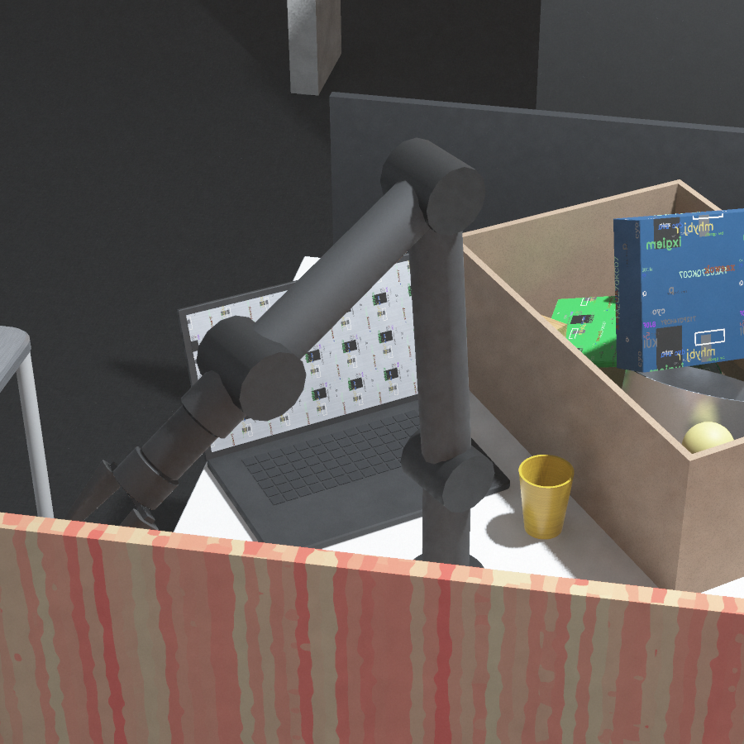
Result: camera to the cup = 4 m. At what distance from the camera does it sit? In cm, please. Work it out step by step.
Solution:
Depth ≈ 400.0 cm (as stated)
No estimate is needed, so the answer is 400.0 cm.
